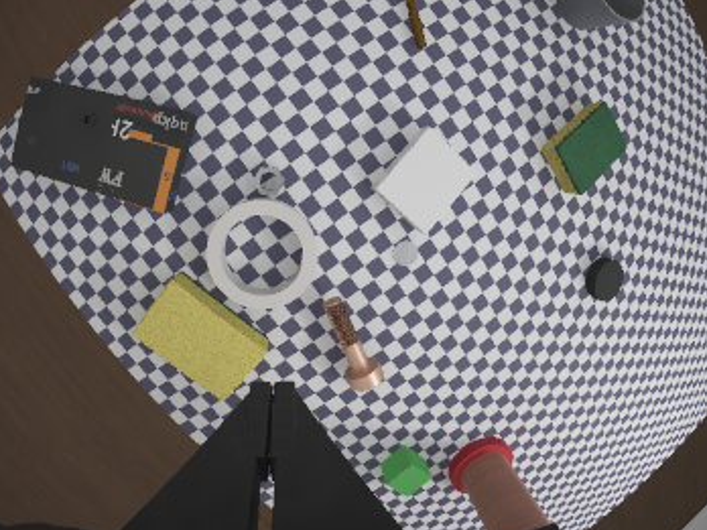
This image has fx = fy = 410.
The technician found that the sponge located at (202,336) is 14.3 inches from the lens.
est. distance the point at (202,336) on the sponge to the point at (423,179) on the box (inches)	10
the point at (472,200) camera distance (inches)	16.2
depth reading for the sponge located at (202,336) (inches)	14.3
